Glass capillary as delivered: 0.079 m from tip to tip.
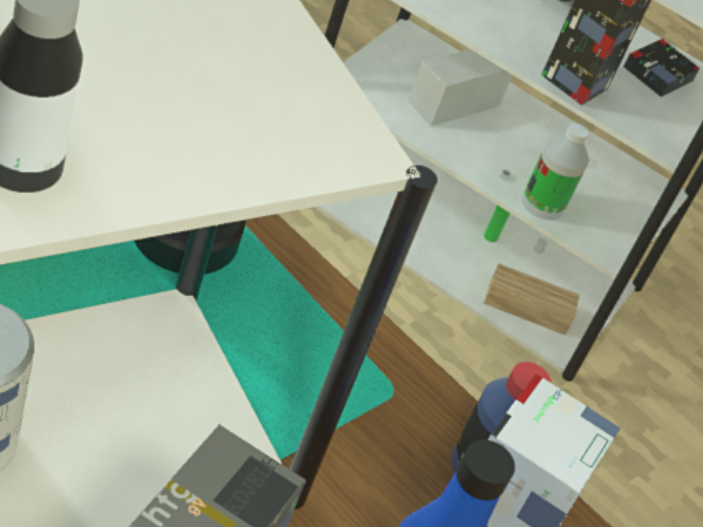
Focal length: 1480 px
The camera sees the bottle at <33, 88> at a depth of 0.713 m.
